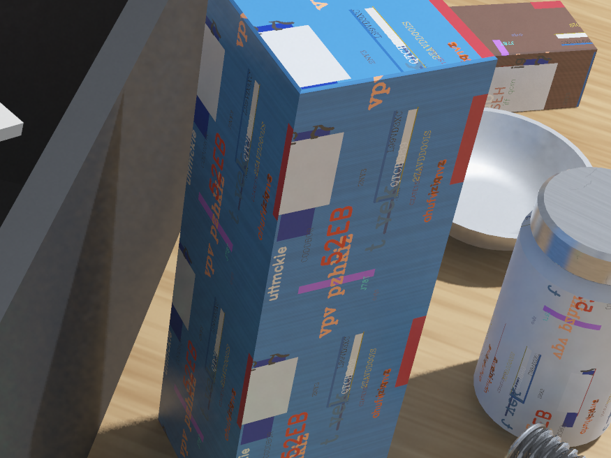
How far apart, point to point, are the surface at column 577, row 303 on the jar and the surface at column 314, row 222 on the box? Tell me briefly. It's about 141 mm.
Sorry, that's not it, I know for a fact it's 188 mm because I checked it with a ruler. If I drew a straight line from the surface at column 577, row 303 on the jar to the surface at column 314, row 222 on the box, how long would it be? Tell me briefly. The stated value is 188 mm.
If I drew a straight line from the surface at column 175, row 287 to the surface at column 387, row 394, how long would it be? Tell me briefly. It comes to 115 mm.
